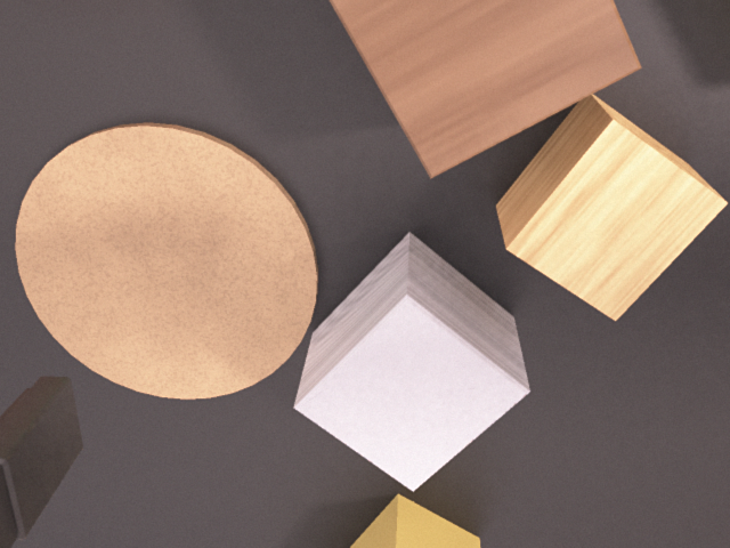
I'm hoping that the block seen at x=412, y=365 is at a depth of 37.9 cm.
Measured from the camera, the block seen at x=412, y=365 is 21.8 cm away.
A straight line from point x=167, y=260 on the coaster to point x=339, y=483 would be 11.3 cm long.
